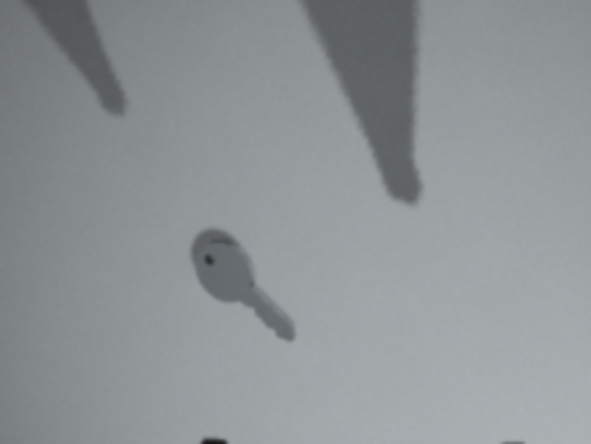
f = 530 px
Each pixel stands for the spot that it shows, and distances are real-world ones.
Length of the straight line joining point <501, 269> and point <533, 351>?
~3.1cm

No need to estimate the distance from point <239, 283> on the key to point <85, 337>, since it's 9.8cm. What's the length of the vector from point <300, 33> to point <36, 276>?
~16.8cm

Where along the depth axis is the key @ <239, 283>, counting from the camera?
~18.2cm

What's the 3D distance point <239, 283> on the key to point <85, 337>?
9.8cm

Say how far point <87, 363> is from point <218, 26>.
~16.7cm

